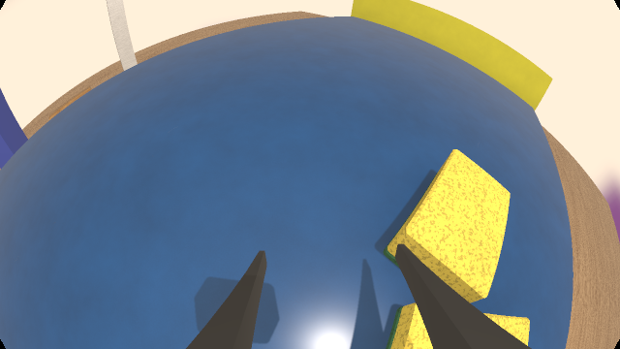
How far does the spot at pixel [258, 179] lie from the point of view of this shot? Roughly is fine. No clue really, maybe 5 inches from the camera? about 6 inches
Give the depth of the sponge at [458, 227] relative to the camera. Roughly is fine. about 4 inches
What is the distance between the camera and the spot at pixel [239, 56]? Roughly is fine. about 13 inches
